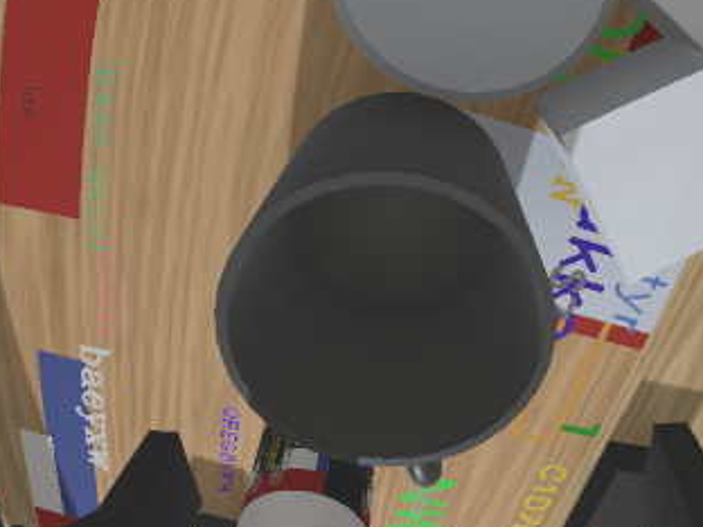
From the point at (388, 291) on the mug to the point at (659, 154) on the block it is 0.119 metres.
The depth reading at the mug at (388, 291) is 0.254 metres.
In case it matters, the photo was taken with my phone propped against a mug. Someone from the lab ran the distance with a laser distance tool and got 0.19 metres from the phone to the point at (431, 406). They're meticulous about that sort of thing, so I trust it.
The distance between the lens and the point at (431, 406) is 0.19 metres.
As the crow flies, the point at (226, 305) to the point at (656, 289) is 0.179 metres.
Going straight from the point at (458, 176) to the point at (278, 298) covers 0.084 metres.
